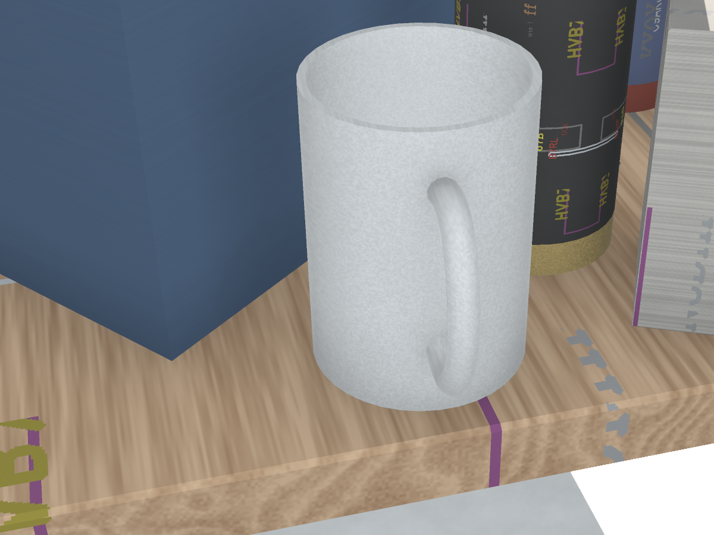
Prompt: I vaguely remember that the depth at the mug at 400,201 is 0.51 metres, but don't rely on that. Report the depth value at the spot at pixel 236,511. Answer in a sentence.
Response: It's 0.418 metres away.

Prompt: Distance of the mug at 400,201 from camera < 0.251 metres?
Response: no

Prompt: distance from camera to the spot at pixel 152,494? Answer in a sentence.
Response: It's 0.405 metres away.

